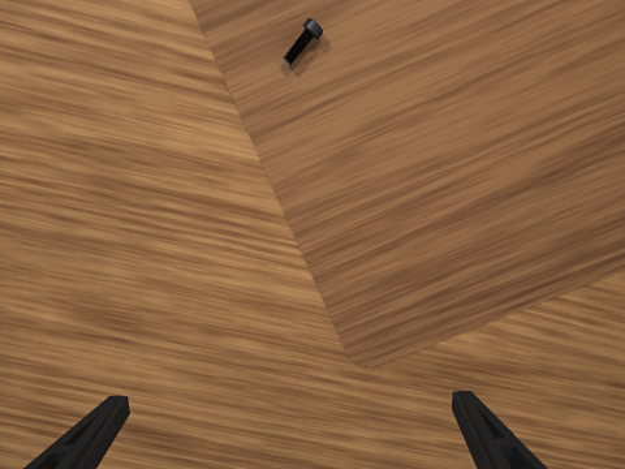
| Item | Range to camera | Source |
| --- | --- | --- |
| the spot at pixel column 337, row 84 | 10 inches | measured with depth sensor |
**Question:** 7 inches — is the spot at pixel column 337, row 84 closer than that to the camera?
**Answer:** no

